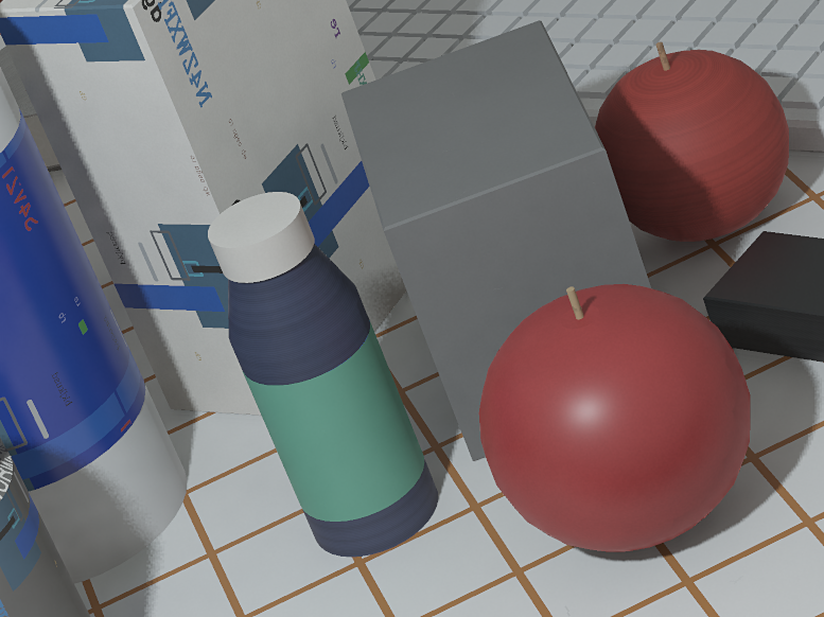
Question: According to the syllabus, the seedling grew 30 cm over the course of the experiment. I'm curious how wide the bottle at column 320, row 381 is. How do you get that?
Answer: Depth ≈ 83.5 cm
Edges: (255, 399), (380, 347)
Apparent size = sqrt((380 - 255)^2 + (399 - 347)^2) = 135 px
Focal length ≈ 2670 px
True size = depth * apparent size / focal length = 83.5 * 135 / 2670 = 4.2 cm
